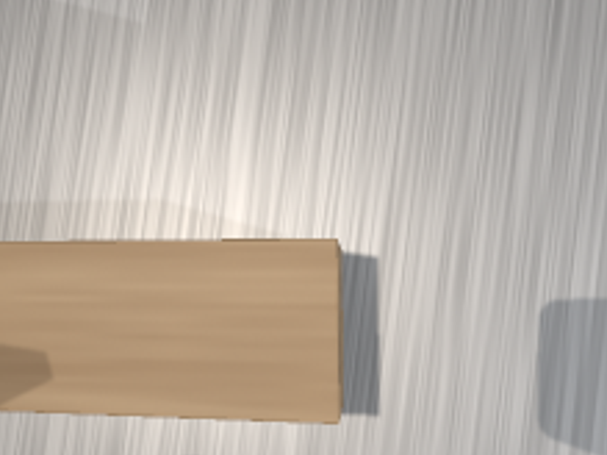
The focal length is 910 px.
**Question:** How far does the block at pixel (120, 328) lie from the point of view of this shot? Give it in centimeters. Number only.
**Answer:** 22

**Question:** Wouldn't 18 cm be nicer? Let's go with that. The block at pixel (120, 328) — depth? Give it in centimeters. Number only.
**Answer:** 22

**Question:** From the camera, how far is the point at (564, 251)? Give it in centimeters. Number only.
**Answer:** 26.6

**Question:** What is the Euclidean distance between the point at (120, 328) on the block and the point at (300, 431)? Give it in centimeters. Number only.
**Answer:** 7.1

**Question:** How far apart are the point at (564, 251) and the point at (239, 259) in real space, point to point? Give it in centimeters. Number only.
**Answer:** 9.7

